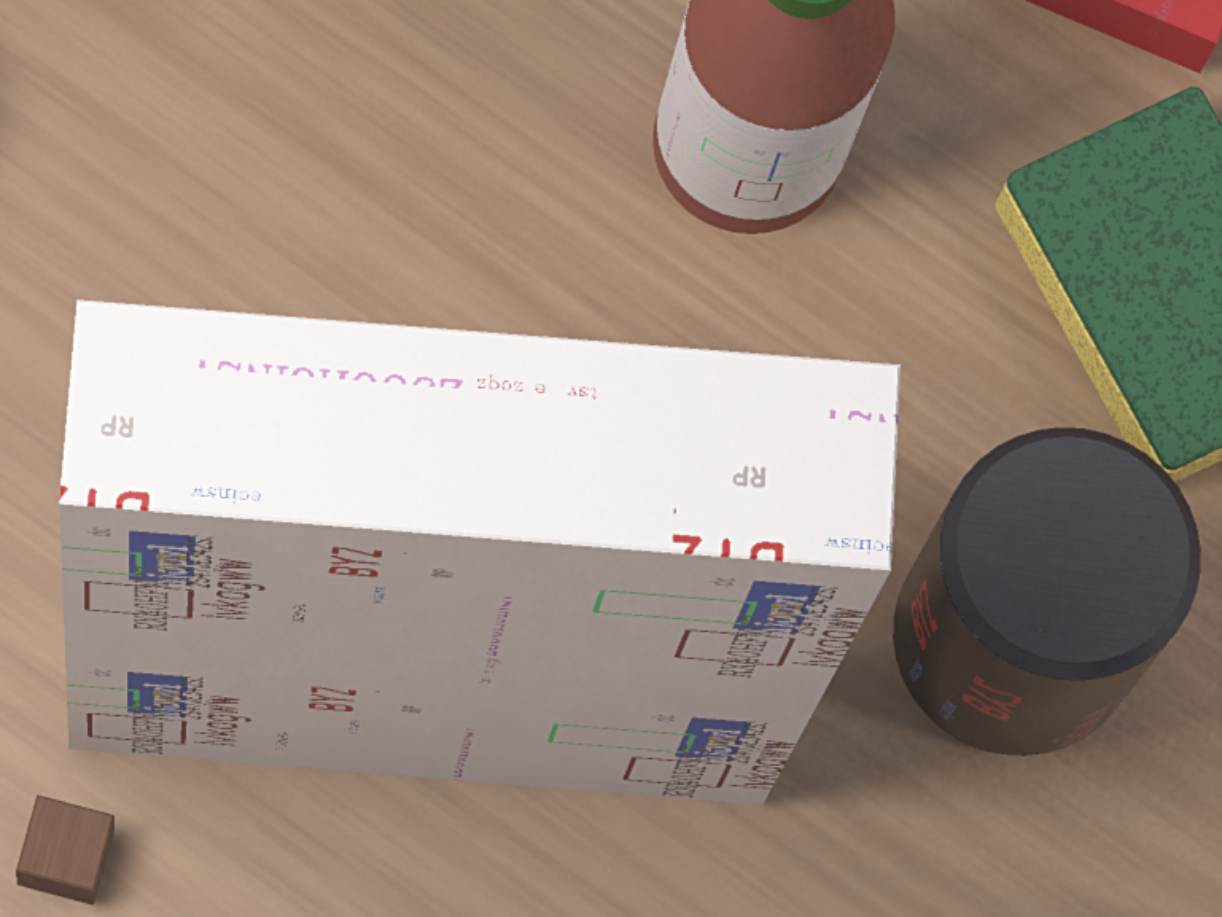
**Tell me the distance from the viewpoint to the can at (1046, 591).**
about 159 cm

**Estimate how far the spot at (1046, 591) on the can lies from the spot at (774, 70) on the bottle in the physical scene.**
about 17 cm

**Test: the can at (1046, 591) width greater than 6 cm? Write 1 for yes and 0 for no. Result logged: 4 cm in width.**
0

